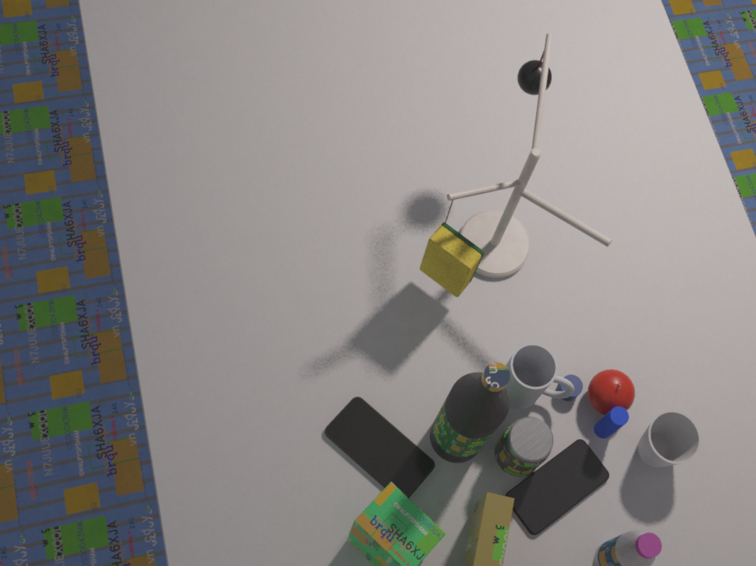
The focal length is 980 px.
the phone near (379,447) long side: 14.9 centimeters
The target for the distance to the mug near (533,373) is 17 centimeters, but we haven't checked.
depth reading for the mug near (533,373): 141.7 centimeters
